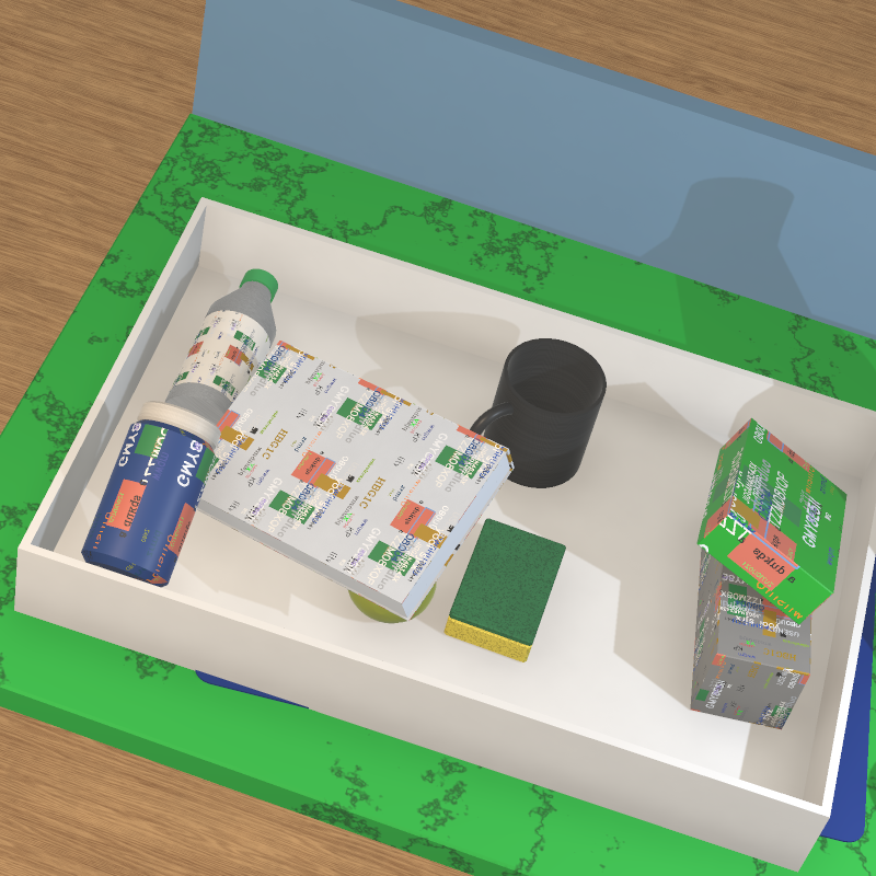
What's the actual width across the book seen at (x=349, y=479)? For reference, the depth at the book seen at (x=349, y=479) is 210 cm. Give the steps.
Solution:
Depth ≈ 210.0 cm (given)
Edge pixels: (302, 565), (392, 393)
Apparent size = √((392 - 302)² + (565 - 393)²) = 194 px
Focal length ≈ 2240 px
Real size = depth · apparent size / focal length = 210.0 · 194 / 2240 = 18.2 cm
